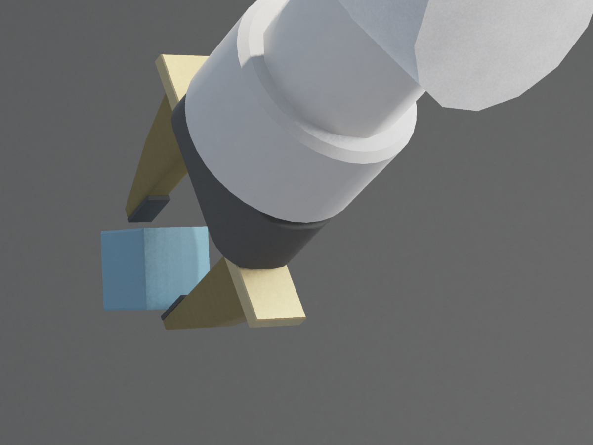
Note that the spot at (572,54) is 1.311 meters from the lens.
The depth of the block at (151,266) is 0.84 meters.
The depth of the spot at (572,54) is 1.311 meters.
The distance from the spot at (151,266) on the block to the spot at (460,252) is 0.362 meters.
